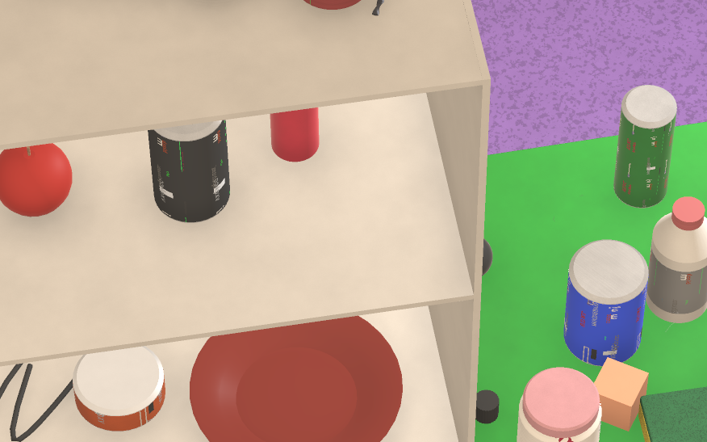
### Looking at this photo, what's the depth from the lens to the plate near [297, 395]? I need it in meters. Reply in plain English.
The distance between the lens and the plate near [297, 395] is 2.93 meters.

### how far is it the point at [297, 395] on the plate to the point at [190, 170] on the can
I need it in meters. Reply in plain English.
Between the point at [297, 395] on the plate and the point at [190, 170] on the can, the distance is 0.37 meters.

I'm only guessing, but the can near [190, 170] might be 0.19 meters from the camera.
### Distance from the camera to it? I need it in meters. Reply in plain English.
Relative to the camera, the can near [190, 170] sits at a depth of 2.63 meters.

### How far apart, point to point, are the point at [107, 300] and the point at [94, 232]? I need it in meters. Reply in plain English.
From the point at [107, 300] to the point at [94, 232] it is 0.07 meters.

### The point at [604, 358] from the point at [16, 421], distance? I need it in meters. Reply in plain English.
A straight line from the point at [604, 358] to the point at [16, 421] would be 0.55 meters long.

